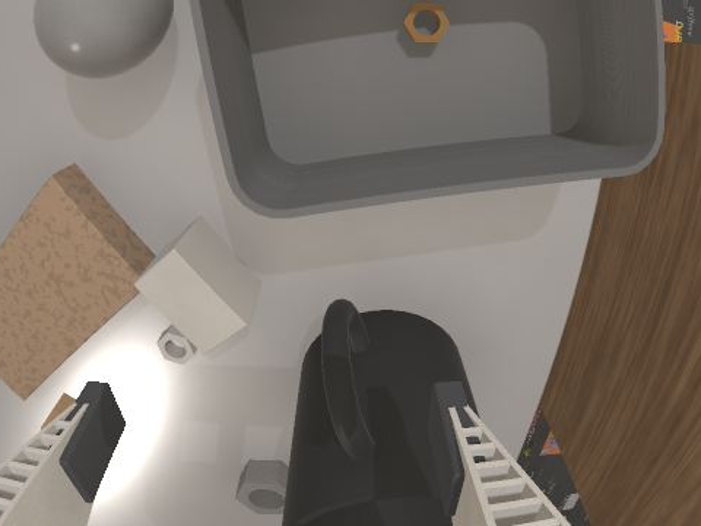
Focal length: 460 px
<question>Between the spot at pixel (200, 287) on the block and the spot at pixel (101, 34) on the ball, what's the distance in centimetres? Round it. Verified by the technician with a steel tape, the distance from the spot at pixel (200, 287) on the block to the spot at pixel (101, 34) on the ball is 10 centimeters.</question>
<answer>10 centimeters</answer>
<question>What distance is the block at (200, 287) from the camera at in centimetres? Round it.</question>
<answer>The depth is 17 centimeters.</answer>
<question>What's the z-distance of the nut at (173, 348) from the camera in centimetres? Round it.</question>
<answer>The camera is 23 centimeters from the nut at (173, 348).</answer>
